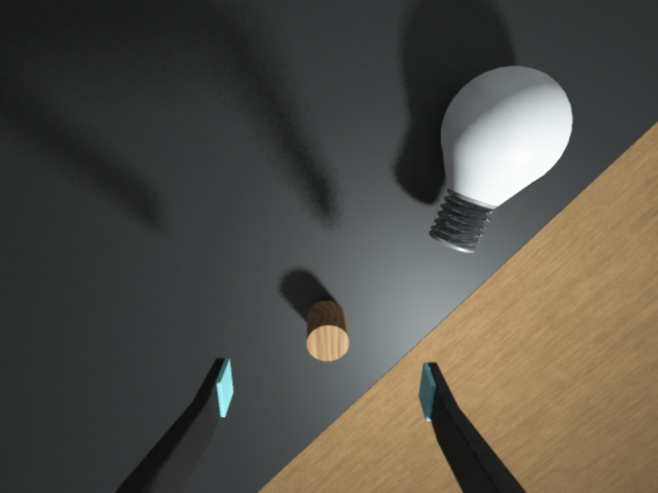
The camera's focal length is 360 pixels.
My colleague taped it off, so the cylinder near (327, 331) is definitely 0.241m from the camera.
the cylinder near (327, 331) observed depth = 0.241m
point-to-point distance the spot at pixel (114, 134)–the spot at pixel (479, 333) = 1.617m
